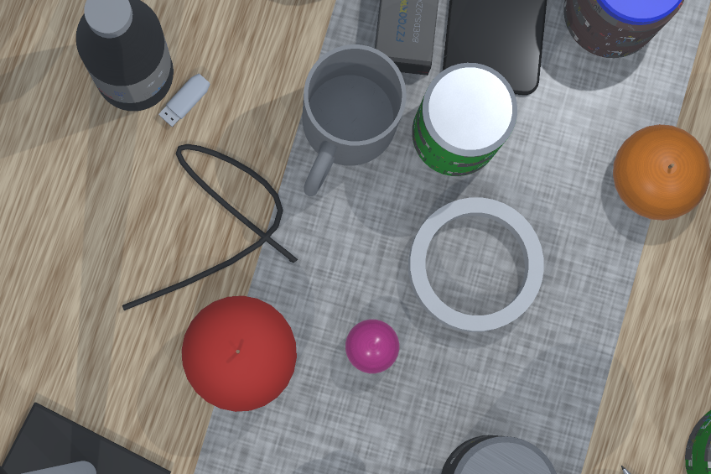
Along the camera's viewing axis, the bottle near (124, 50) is 1.33 meters out.
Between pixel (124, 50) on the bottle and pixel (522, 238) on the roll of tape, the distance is 0.34 meters.
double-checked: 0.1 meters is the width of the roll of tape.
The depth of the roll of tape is 1.47 meters.
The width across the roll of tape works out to 0.1 meters.
